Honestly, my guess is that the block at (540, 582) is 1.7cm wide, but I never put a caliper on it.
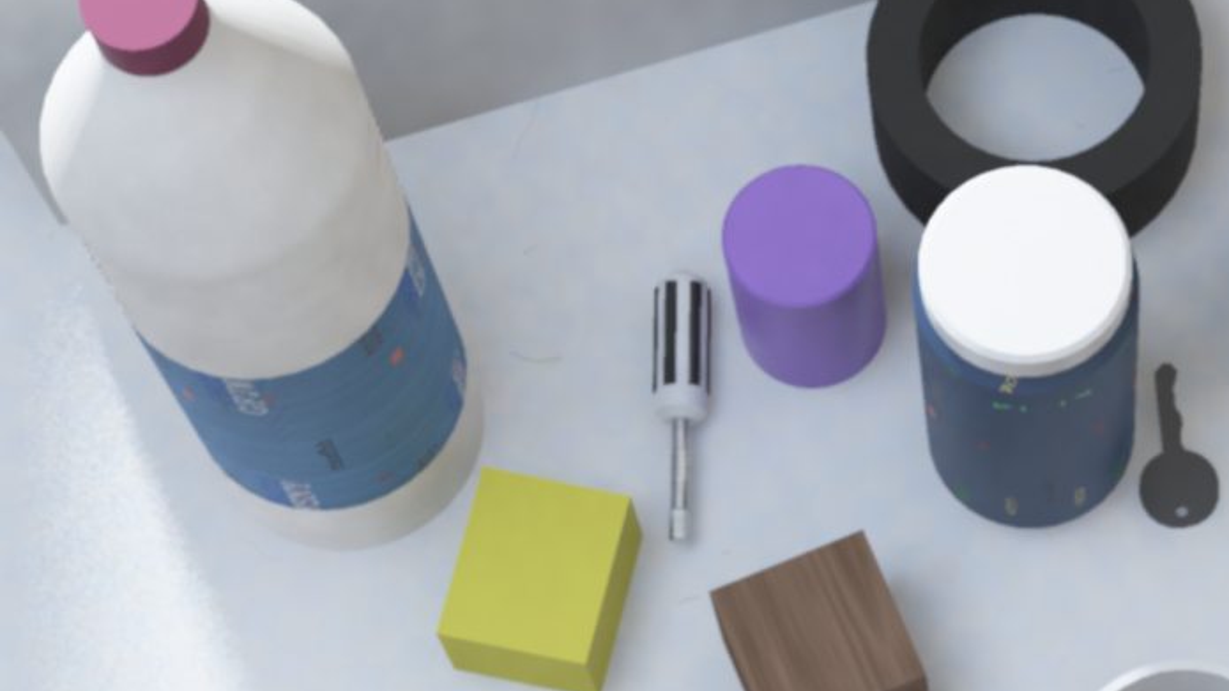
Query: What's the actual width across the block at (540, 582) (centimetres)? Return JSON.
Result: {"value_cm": 5.4}
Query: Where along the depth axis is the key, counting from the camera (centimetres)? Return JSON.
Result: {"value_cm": 130}
